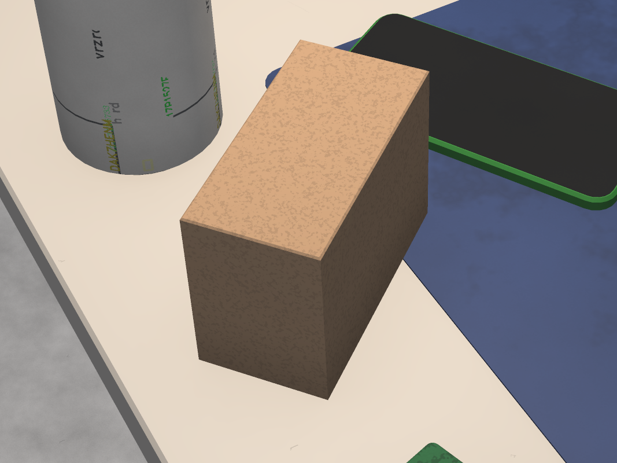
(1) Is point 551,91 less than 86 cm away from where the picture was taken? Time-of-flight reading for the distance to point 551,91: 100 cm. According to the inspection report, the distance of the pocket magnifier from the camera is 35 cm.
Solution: No.
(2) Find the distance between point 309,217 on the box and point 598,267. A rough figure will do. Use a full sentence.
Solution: Going straight from point 309,217 on the box to point 598,267 covers 20 cm.
